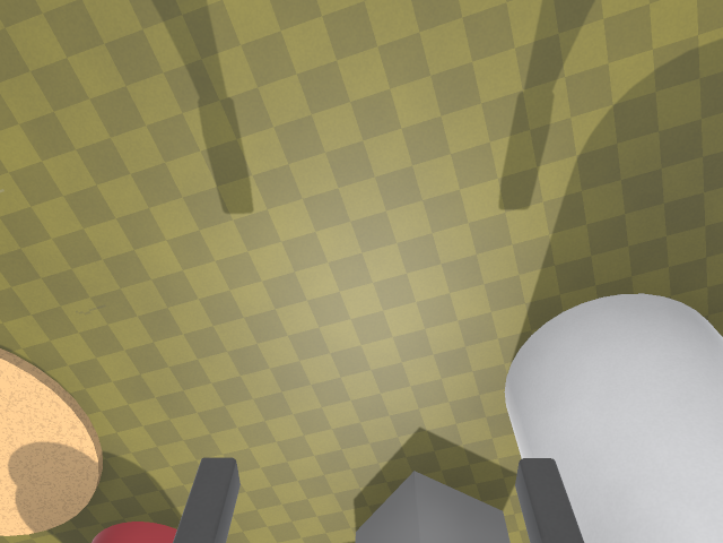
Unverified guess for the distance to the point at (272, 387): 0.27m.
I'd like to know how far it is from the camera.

0.206m

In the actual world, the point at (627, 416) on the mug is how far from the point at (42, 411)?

0.192m

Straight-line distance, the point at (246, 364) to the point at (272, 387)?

0.013m

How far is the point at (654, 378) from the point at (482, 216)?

0.063m

